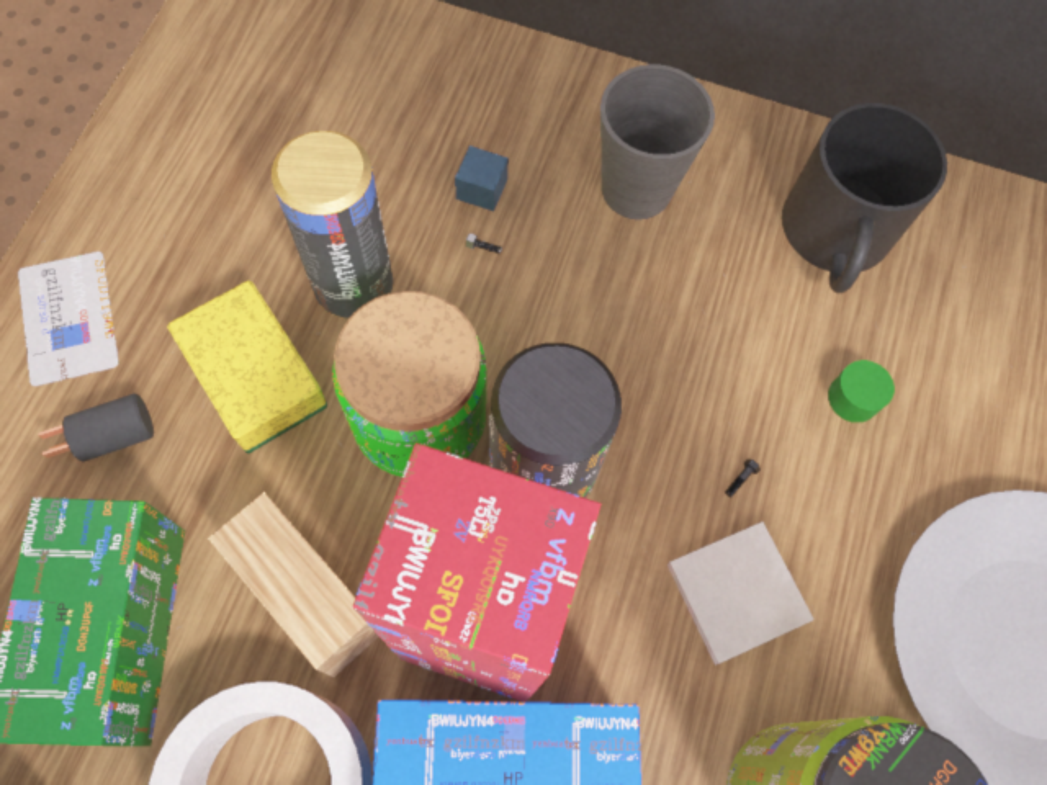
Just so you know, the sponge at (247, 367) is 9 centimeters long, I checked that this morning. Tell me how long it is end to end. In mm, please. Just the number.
90
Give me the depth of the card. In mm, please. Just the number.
570
